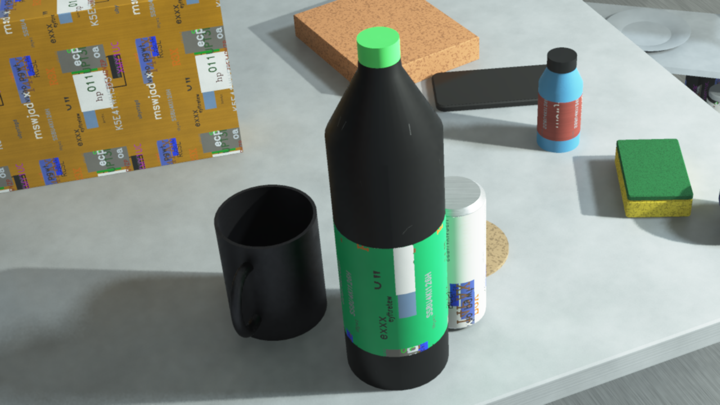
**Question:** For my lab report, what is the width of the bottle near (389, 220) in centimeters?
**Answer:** The width of the bottle near (389, 220) is 8.6 centimetres.

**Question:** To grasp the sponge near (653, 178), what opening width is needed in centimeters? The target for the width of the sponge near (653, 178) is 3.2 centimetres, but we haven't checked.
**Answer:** The true width of the sponge near (653, 178) is 6.6 centimetres.

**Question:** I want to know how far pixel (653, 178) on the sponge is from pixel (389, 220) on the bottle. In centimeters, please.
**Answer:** Pixel (653, 178) on the sponge and pixel (389, 220) on the bottle are 37.9 centimetres apart.

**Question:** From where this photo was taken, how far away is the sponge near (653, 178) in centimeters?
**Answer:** The depth of the sponge near (653, 178) is 111.8 centimetres.

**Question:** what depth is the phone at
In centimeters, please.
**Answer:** The z-distance from the camera to the phone is 130.1 centimetres.

